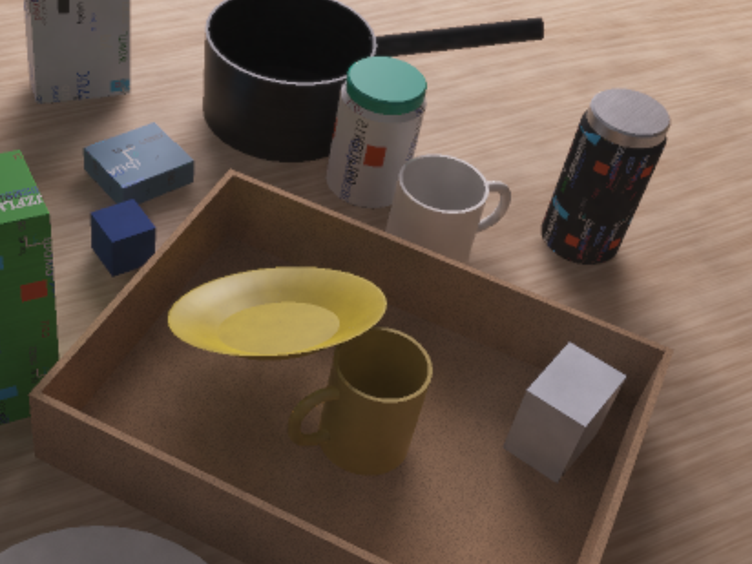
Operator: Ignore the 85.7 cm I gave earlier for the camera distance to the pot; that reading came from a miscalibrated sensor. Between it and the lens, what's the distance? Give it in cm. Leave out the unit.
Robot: 119.8
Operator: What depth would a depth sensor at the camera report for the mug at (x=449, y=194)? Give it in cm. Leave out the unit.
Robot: 103
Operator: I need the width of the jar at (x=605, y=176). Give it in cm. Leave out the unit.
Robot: 7.3
